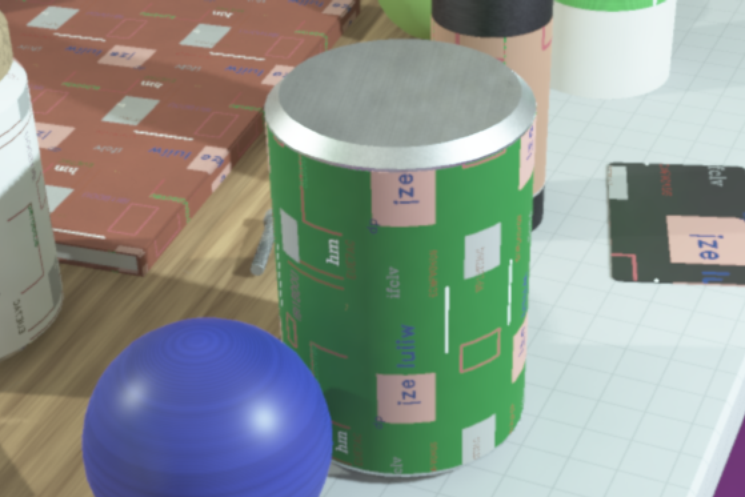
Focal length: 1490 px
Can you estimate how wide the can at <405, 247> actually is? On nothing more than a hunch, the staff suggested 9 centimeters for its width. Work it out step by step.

Distance from the camera ≈ 41.8 cm
Endpoints: (276, 258), (529, 258)
Size in the image = 529 - 276 = 253 px
Actual size = distance from the camera × size in the image / focal length = 41.8 × 253 / 1490 = 7.1 cm
